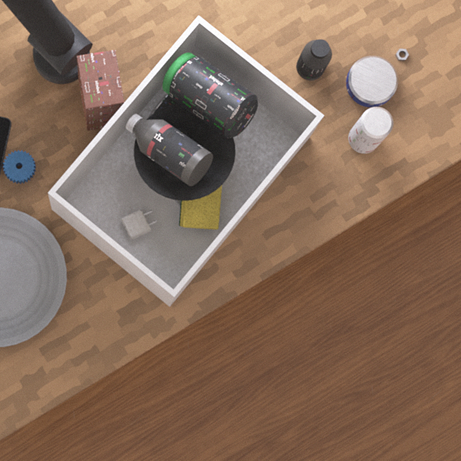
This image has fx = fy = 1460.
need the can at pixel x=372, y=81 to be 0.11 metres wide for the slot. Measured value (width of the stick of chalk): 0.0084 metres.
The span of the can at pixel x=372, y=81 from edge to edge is 0.09 metres.
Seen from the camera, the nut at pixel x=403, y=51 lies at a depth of 2.53 metres.
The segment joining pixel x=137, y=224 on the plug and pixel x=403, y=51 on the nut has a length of 0.55 metres.
